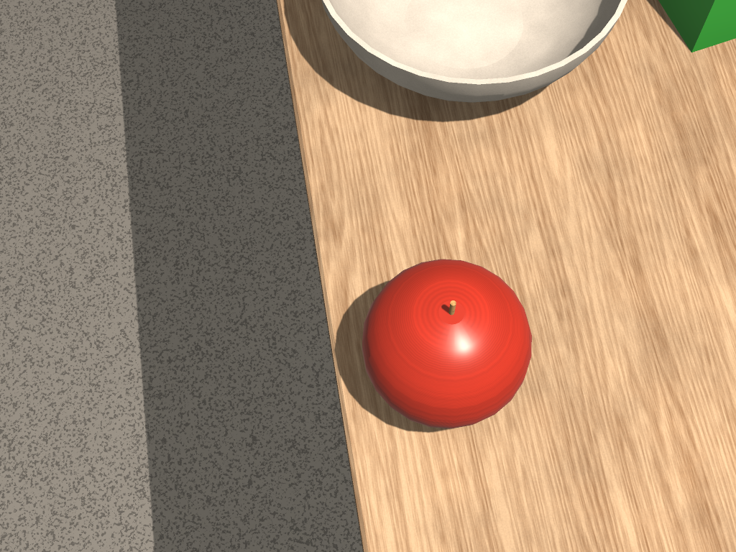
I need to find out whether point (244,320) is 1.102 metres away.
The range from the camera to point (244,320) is 1.531 metres.
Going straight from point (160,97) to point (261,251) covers 0.341 metres.
